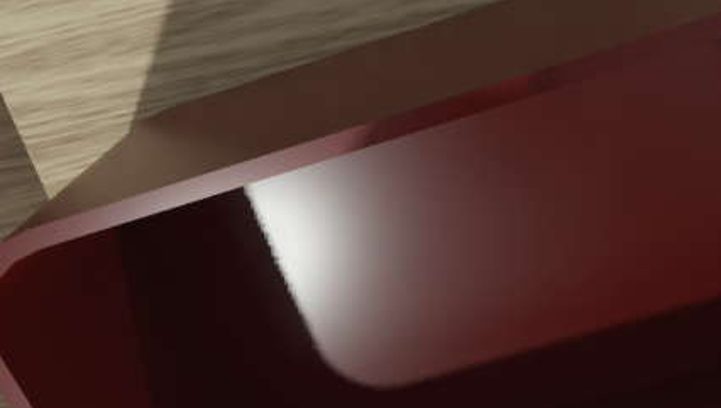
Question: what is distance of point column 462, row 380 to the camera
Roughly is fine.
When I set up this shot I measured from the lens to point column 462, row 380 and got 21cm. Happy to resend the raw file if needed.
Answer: 21cm

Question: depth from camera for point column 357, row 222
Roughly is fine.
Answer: 20cm

